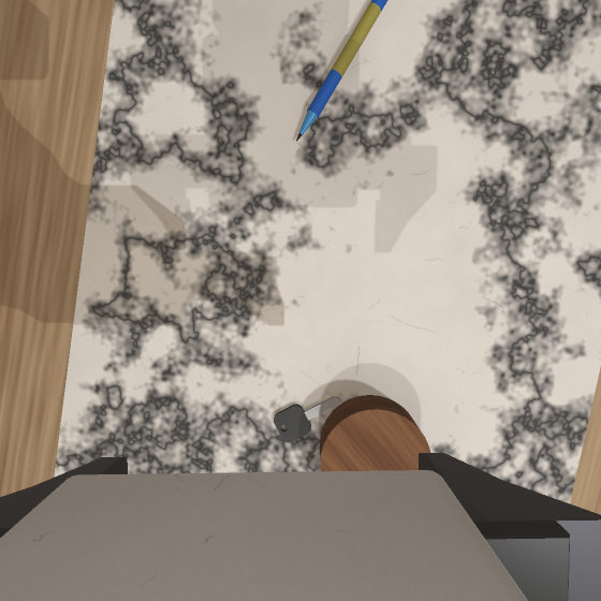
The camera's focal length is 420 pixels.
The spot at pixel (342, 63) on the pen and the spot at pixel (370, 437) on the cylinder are 206 mm apart.
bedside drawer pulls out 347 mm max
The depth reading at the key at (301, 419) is 251 mm.
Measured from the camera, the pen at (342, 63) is 232 mm away.
